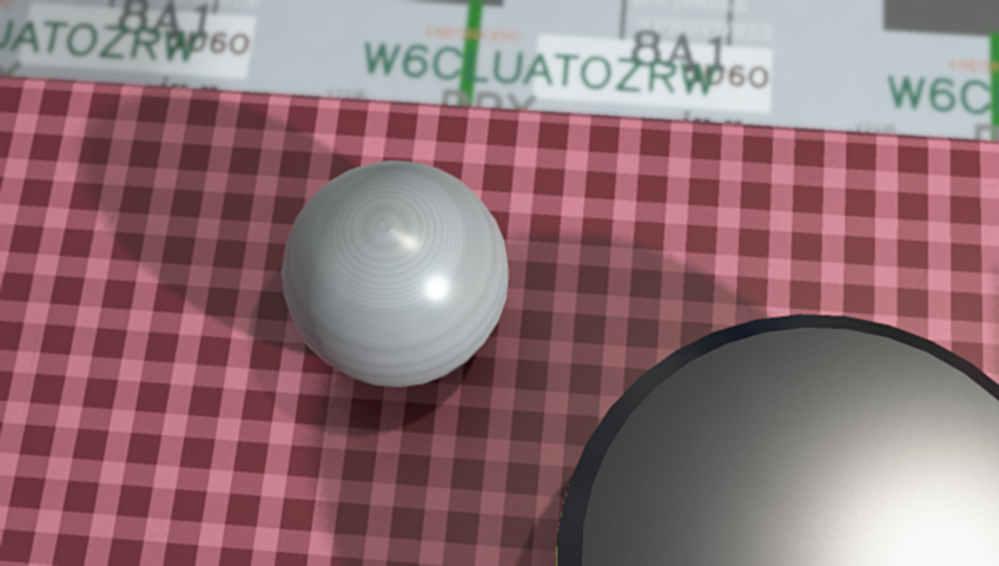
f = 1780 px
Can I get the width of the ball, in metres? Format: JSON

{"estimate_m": 0.038}

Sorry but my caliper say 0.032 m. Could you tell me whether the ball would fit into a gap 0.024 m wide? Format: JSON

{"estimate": false}

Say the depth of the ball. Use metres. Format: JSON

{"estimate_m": 0.245}

